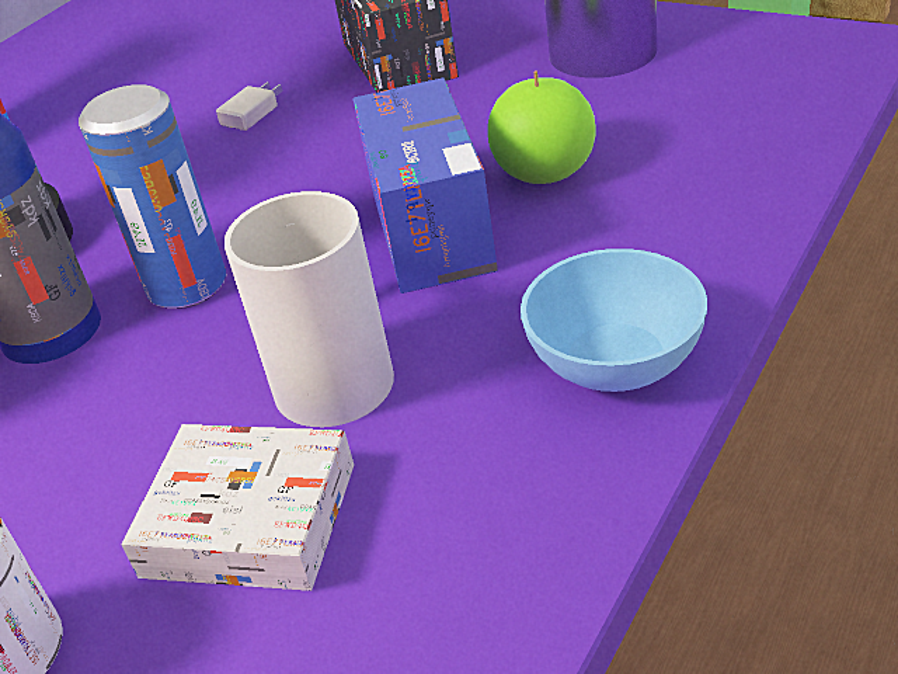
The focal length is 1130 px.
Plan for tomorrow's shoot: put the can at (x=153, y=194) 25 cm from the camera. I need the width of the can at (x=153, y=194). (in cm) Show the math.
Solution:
Distance ≈ 67.6 cm
Endpoints: (113, 210), (196, 183)
Size in pixels = √((196 - 113)² + (210 - 183)²) = 87 px
True size = distance × size in pixels / focal length = 67.6 × 87 / 1130 = 5.2 cm
